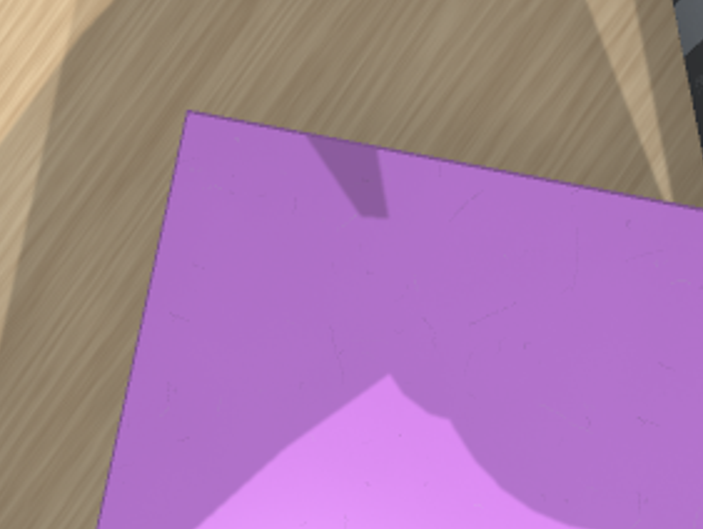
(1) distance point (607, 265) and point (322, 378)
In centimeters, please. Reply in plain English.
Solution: Around 6.1cm.
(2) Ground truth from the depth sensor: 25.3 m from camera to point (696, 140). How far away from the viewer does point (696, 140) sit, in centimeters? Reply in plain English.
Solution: Roughly 25.3cm. The 25.3 m figure must have the wrong number or unit.
